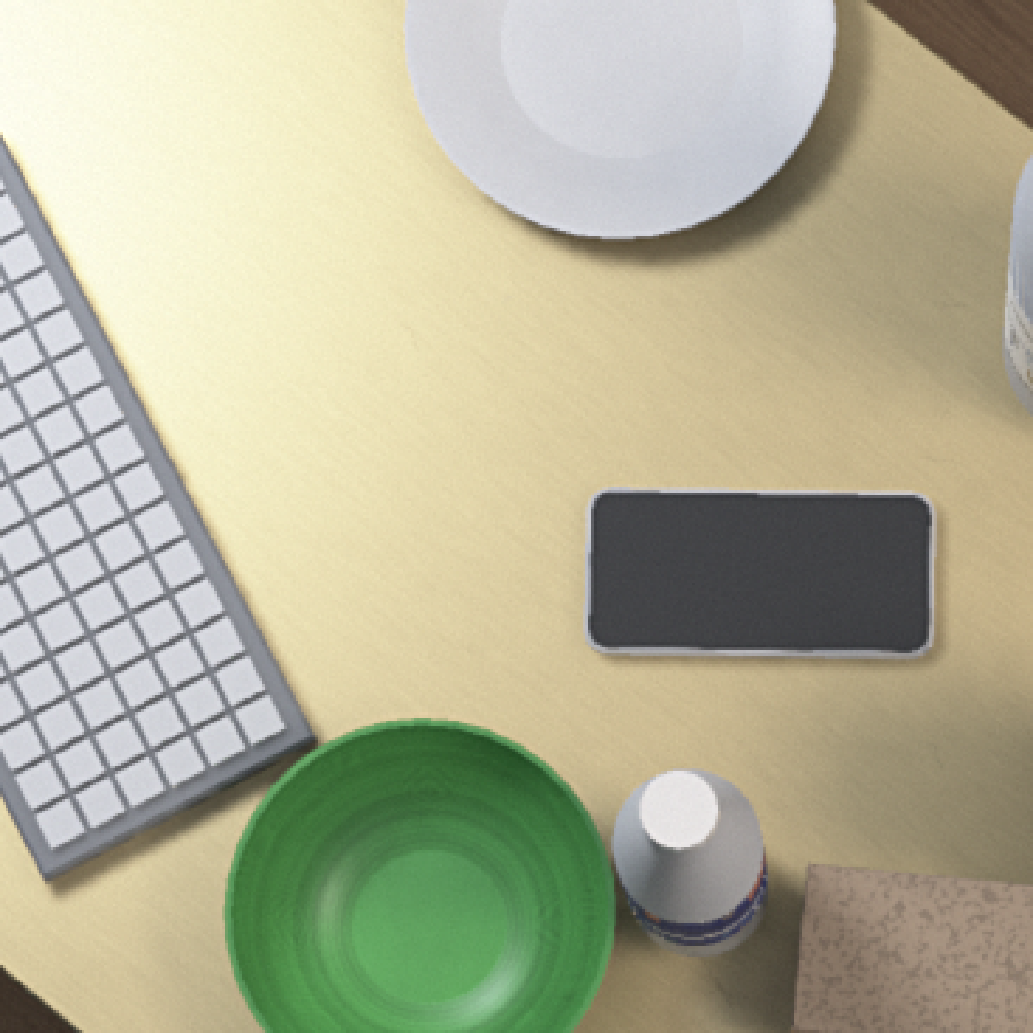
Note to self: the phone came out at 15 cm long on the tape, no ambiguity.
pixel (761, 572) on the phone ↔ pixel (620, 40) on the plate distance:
25 cm.
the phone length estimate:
15 cm.
